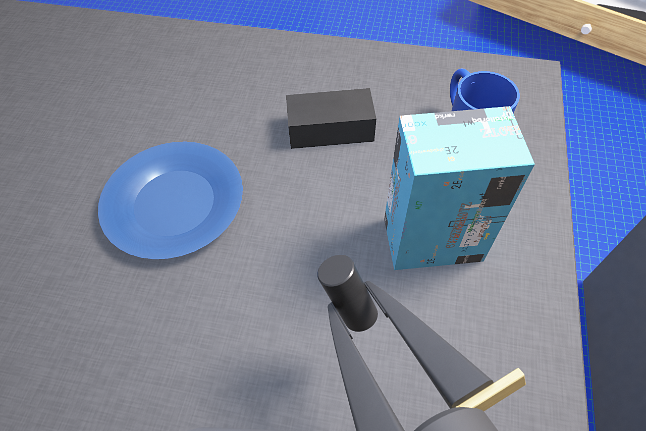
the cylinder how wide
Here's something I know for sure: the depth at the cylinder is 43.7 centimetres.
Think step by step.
Depth ~ 43.7 cm (as stated)
Edges: (332, 301), (364, 285)
Apparent size = sqrt((364 - 332)**2 + (301 - 285)**2) = 36 px
Focal length ~ 500 px
True size = depth * apparent size / focal length = 43.7 * 36 / 500 = 3.1 cm
